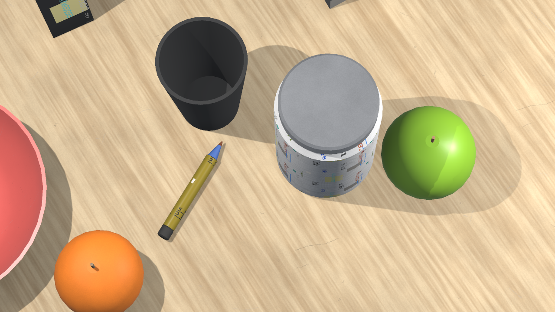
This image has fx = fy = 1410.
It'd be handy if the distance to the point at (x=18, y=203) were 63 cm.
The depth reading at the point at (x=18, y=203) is 117.3 cm.
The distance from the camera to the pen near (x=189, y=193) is 117.6 cm.
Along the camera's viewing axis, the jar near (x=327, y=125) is 105.2 cm out.
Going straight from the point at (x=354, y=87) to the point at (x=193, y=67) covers 18.3 cm.
